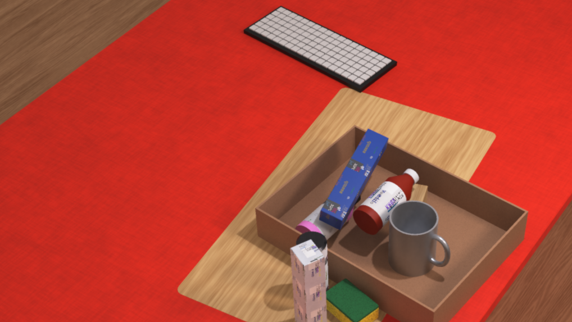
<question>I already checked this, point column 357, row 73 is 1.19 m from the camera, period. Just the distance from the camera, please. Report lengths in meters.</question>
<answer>1.19</answer>
